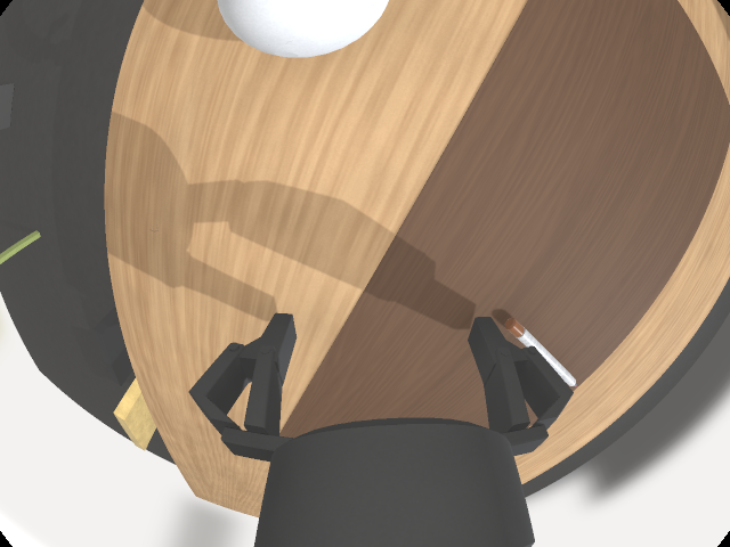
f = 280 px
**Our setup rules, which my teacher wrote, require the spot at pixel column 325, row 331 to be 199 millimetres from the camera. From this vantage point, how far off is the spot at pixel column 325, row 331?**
Roughly 145 millimetres.

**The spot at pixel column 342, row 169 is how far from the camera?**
Roughly 104 millimetres.

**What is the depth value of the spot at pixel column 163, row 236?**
Roughly 119 millimetres.

